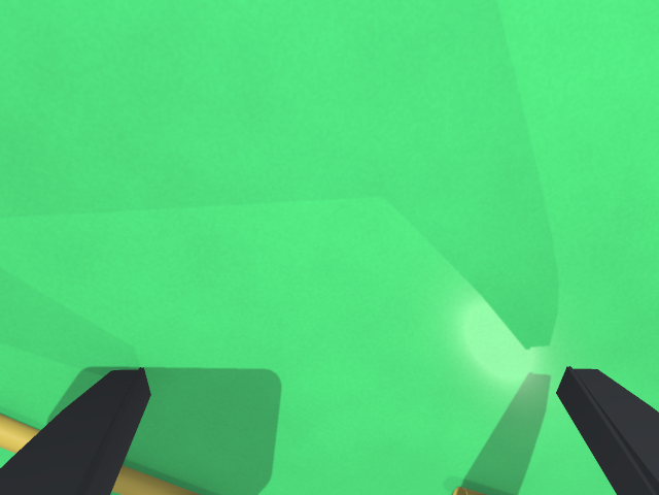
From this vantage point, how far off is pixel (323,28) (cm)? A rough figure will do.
7 centimetres
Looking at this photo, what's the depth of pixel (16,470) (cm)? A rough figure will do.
7 centimetres
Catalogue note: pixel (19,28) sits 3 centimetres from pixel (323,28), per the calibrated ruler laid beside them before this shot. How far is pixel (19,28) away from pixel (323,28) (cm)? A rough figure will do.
3 centimetres
